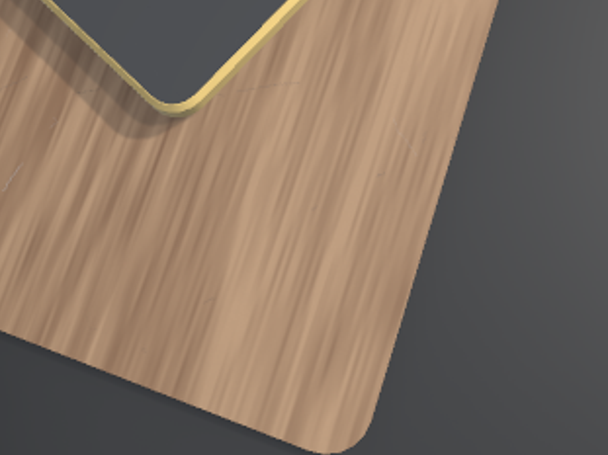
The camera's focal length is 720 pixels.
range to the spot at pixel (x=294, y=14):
211 millimetres
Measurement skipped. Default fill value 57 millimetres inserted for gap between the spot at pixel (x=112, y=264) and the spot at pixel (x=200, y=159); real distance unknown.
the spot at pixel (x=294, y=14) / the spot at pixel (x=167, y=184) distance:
63 millimetres
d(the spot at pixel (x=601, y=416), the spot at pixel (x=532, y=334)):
25 millimetres
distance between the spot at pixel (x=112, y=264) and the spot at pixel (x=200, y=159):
39 millimetres
